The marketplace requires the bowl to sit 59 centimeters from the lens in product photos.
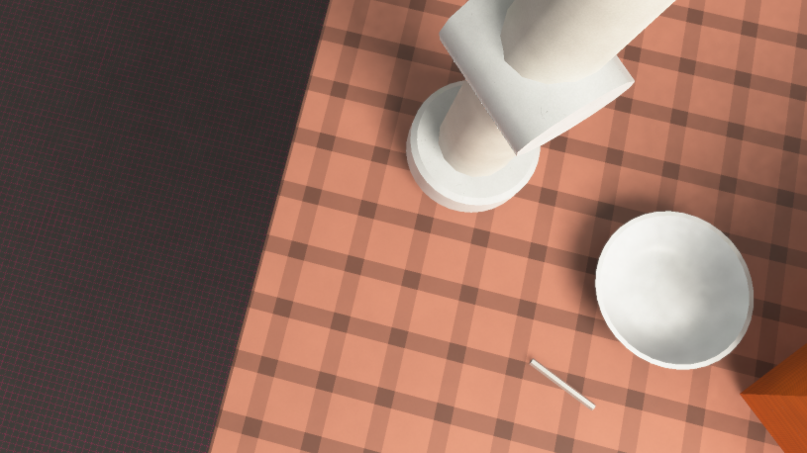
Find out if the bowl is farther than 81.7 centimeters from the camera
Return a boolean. False
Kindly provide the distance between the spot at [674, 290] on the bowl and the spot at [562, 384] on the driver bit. 10.1 centimeters.
